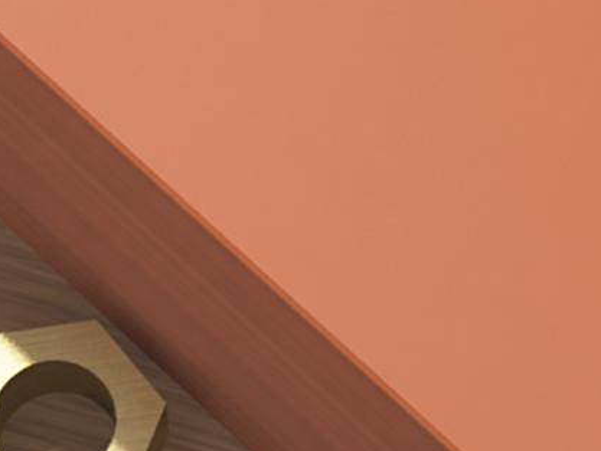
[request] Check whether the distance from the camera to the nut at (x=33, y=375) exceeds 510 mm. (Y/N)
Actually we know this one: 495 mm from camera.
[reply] N
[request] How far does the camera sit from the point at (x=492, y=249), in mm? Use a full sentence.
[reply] The camera sees the point at (x=492, y=249) at a depth of 425 mm.
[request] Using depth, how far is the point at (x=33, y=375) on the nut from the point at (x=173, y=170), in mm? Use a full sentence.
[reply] From the point at (x=33, y=375) on the nut to the point at (x=173, y=170) it is 77 mm.
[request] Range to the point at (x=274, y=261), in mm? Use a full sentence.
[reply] The camera is separated from the point at (x=274, y=261) by 424 mm.
